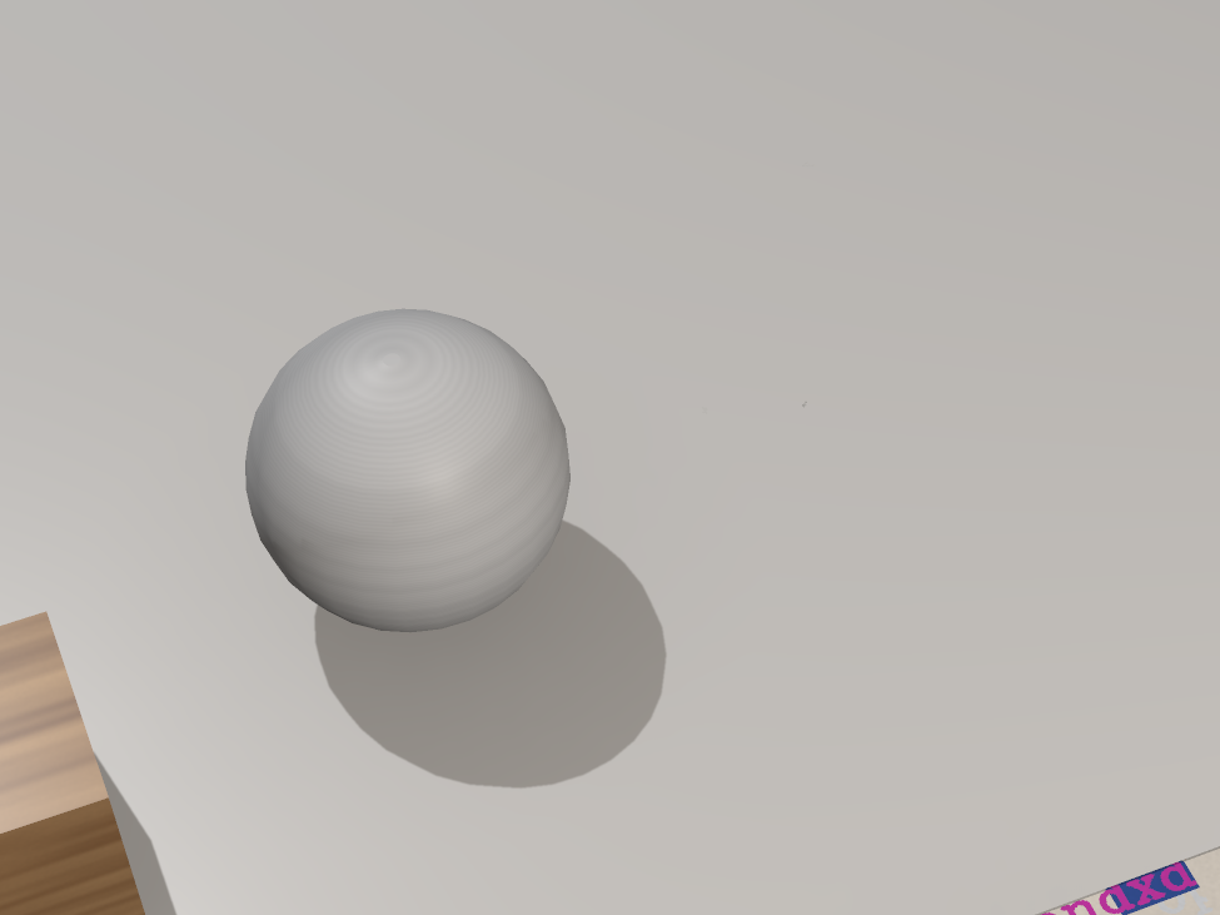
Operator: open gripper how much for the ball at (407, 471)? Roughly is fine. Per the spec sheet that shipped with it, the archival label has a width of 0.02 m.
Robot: Just about 0.06 m.
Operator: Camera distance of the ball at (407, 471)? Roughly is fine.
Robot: It's 0.48 m away.
